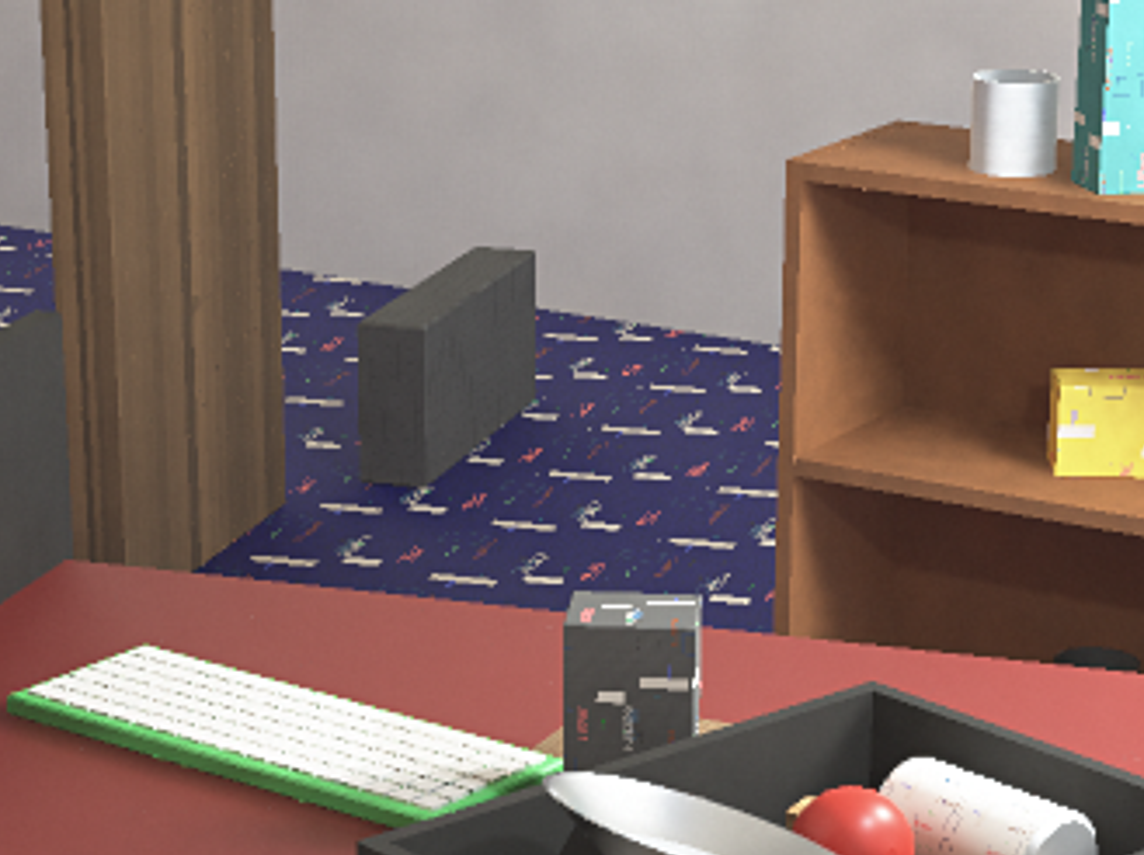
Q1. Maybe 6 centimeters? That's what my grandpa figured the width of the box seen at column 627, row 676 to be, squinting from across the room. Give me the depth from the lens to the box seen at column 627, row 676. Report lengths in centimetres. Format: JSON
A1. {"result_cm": 215}

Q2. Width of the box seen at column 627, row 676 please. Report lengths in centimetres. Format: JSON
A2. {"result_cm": 8}

